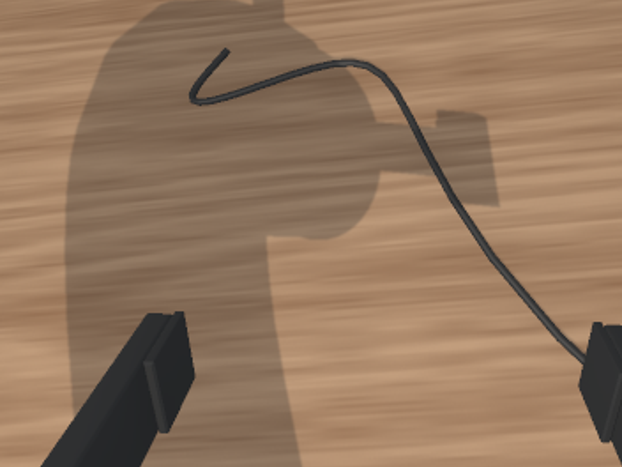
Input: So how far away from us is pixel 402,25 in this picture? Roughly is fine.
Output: ~0.25 m
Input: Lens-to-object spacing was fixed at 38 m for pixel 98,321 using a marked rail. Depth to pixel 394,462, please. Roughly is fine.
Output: ~0.21 m
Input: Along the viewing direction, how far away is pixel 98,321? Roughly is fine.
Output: I think there's been a mix-up: it looks like 0.26 m, not 38 m.
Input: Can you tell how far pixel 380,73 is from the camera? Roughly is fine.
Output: ~0.24 m
